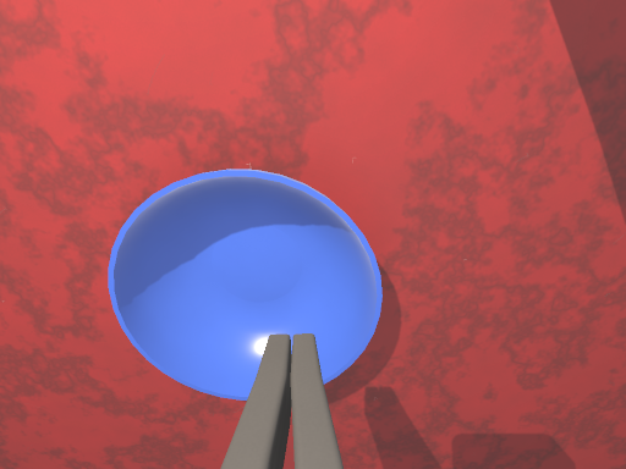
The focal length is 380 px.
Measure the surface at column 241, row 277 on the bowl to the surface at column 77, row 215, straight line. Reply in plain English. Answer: That's roughly 0.11 m.
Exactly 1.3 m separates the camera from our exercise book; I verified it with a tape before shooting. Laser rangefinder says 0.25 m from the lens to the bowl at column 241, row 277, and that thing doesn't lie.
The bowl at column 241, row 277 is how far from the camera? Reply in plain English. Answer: It's 0.25 m away.
